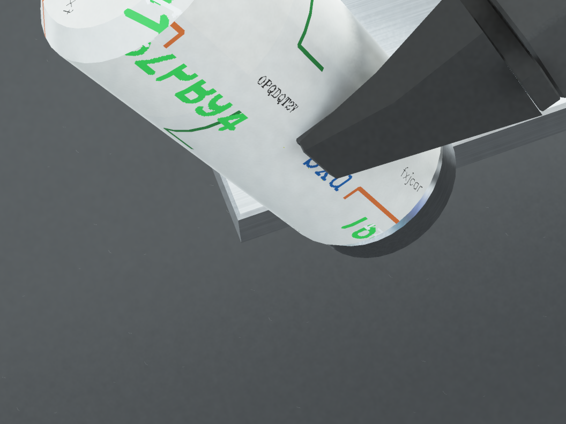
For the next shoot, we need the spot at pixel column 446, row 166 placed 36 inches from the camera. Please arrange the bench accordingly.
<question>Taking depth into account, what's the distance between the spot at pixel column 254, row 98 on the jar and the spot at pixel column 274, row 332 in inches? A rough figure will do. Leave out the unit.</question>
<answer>37</answer>
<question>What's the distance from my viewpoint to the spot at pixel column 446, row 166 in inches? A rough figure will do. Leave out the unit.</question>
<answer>13</answer>
